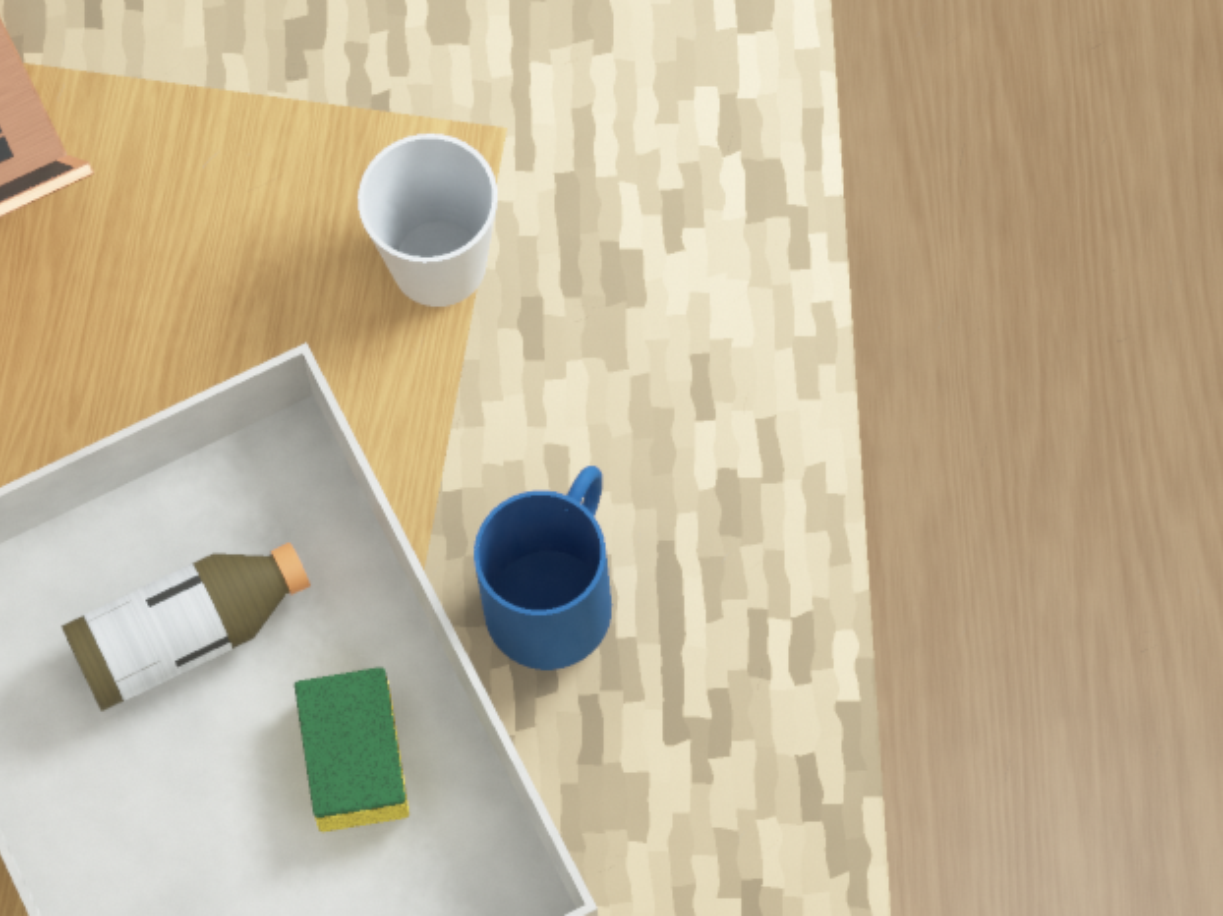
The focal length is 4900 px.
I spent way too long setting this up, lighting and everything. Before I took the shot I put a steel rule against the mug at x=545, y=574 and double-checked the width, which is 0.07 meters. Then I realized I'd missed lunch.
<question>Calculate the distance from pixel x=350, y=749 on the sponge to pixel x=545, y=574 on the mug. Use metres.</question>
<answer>0.15</answer>
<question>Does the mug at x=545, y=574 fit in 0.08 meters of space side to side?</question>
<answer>Yes</answer>
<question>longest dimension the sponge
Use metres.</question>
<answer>0.08</answer>
